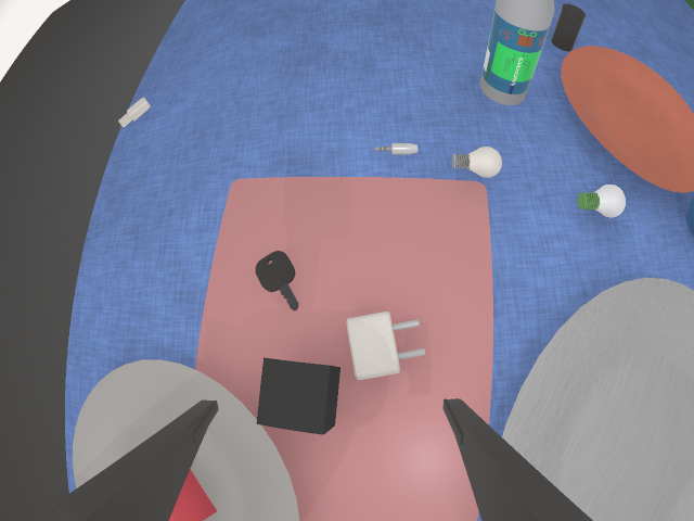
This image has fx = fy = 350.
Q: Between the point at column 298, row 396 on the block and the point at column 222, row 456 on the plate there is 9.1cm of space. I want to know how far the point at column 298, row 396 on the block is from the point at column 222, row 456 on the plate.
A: 9.1cm
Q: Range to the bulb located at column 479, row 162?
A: 24.2cm
